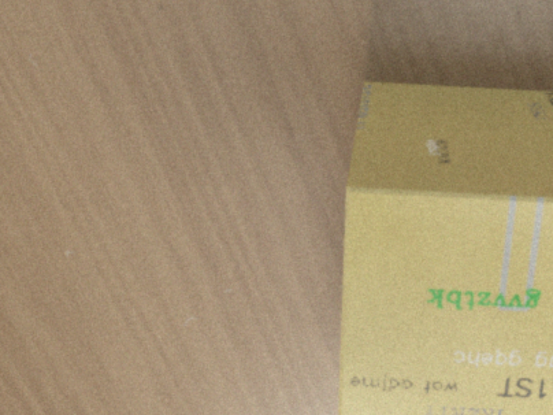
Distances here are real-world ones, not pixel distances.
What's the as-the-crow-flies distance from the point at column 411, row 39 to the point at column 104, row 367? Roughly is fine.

16 cm.

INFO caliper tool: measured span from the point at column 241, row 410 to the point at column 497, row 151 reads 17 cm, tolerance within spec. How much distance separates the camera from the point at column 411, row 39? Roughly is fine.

26 cm.

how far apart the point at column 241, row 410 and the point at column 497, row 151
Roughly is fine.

17 cm.

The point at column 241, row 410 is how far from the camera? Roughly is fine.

32 cm.

